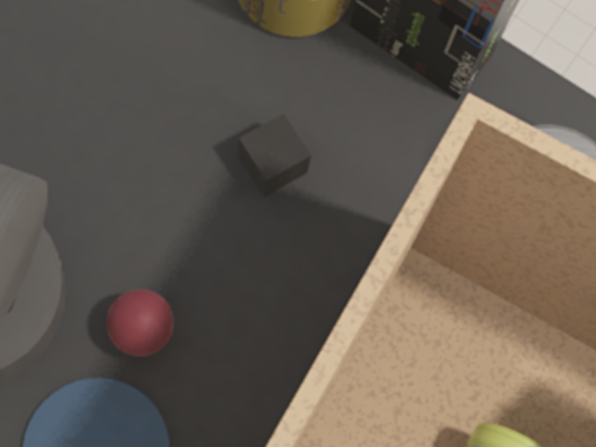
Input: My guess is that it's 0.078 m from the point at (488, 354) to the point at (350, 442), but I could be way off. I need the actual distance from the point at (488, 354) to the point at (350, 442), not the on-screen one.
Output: about 0.101 m
